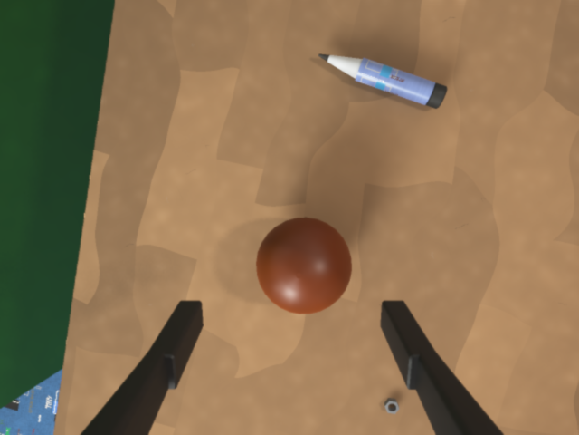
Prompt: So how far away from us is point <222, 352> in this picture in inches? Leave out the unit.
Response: 12.1

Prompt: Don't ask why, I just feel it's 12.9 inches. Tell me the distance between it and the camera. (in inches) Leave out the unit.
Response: 12.1

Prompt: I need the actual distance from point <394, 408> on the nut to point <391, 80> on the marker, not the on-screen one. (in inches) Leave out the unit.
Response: 9.7

